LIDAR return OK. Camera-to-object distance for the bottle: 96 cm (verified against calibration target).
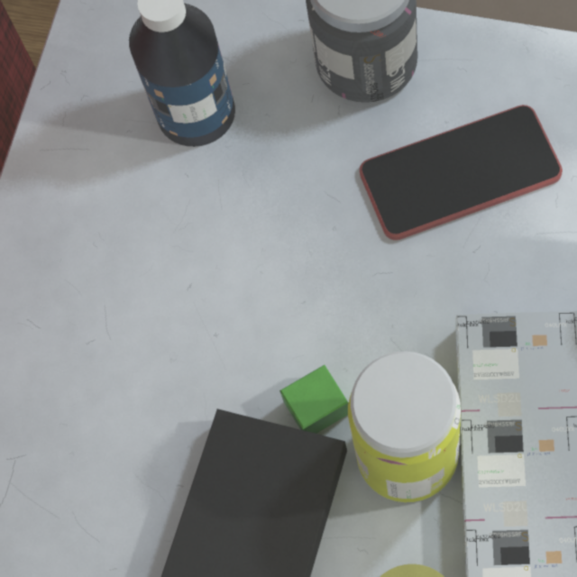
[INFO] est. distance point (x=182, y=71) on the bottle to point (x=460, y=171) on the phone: 21.8 cm
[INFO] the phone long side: 14.2 cm
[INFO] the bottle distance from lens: 96 cm
